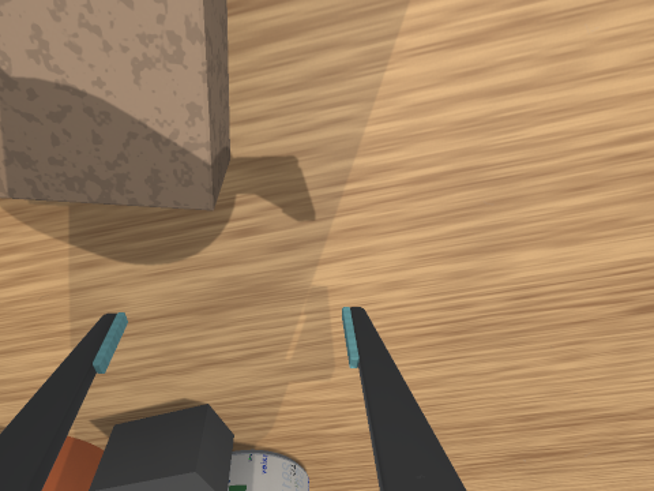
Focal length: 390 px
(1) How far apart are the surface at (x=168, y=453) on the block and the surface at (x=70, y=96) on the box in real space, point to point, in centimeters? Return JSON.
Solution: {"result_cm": 18.2}
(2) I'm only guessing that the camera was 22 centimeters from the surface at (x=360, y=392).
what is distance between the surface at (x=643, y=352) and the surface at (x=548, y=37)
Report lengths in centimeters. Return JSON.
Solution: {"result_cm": 17.1}
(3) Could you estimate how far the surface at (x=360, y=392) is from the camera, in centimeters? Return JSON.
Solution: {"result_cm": 21.6}
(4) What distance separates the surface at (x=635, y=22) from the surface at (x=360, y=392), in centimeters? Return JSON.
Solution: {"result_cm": 18.6}
